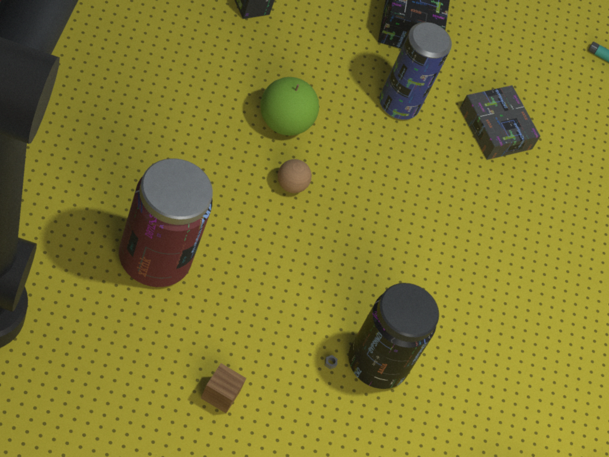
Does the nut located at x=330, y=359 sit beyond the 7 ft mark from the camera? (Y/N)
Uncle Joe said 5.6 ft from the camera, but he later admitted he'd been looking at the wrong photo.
N
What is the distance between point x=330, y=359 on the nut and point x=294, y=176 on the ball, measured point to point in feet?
0.7
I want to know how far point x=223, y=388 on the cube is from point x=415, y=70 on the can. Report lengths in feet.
1.5
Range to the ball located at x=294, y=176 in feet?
6.3
